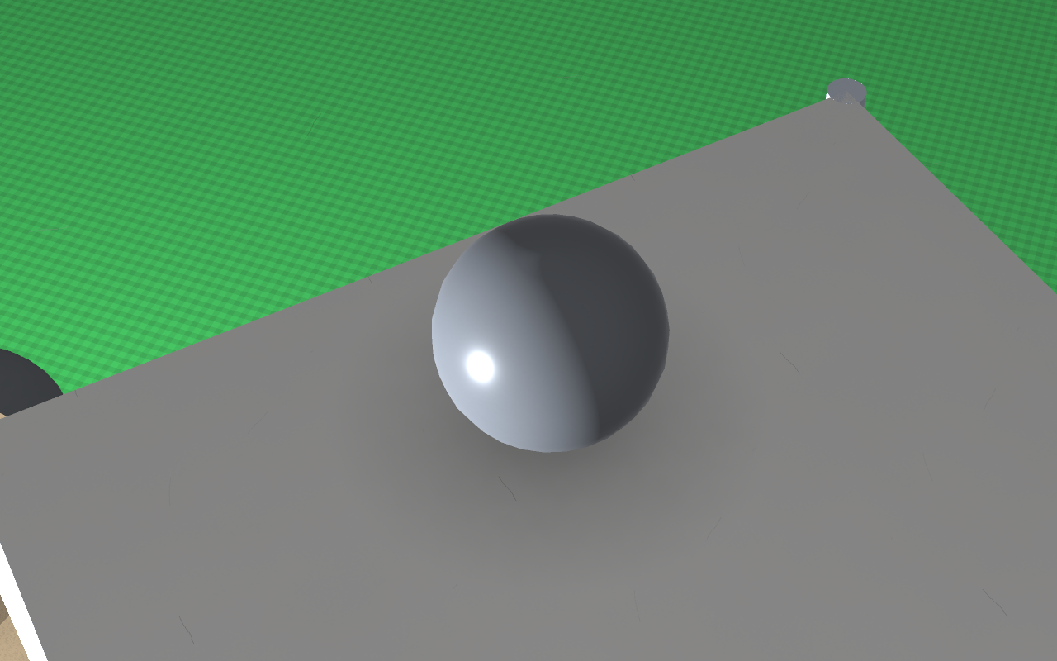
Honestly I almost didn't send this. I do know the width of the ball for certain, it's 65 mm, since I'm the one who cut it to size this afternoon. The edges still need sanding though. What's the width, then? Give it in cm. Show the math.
True span = 6.5 cm (given)
There's nothing to calculate: the width is 6.5 cm.
